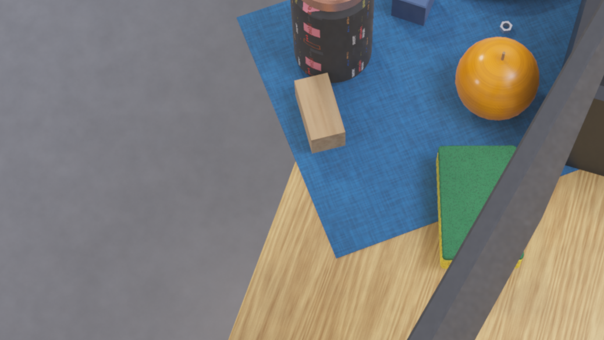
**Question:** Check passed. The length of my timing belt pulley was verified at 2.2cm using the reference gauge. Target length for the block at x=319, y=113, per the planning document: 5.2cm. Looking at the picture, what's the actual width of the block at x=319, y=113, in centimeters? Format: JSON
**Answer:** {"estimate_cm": 3.2}

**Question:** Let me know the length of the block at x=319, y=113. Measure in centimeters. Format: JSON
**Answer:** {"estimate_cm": 6.5}

